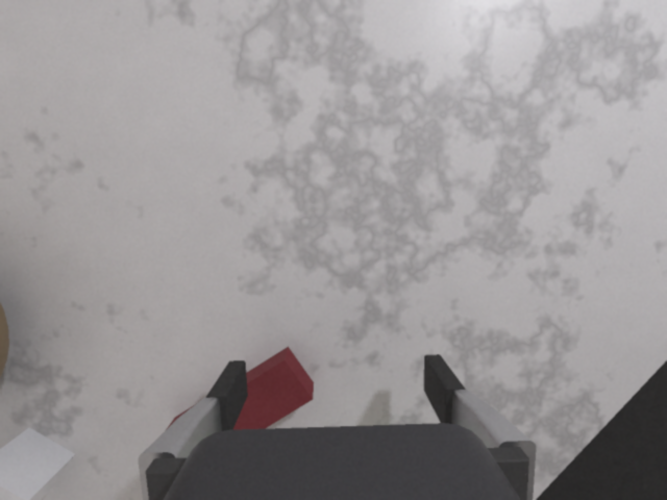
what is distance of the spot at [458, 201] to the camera About 19 centimetres from the camera.
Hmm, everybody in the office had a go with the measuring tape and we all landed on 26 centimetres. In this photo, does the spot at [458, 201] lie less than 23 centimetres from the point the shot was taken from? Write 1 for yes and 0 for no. 0
